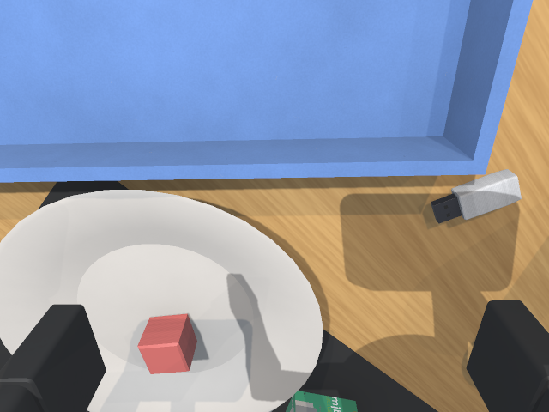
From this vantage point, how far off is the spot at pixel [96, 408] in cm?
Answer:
25.4cm from the camera.
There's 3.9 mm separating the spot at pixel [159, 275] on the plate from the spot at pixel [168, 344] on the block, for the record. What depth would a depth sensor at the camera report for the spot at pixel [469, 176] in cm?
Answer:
I'd estimate 18.5cm.
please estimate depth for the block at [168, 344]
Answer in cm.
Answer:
The block at [168, 344] sits about 20.8cm away.
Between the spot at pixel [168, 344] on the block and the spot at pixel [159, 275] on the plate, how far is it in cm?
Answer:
That 3.9 mm doesn't fit this picture. I'd estimate 3.9cm.
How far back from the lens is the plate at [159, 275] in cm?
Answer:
Roughly 21.5cm from the viewpoint.
